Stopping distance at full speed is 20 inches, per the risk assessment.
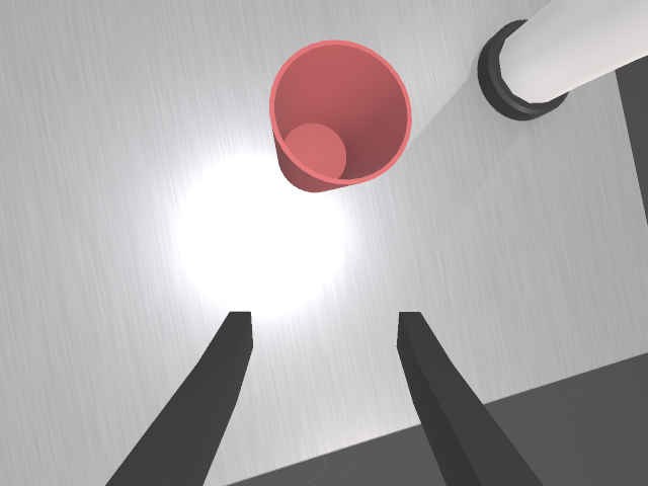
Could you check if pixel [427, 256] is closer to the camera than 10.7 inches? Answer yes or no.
No

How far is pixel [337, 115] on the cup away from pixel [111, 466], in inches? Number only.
12.5

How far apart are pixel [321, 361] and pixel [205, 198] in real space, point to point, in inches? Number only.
6.5

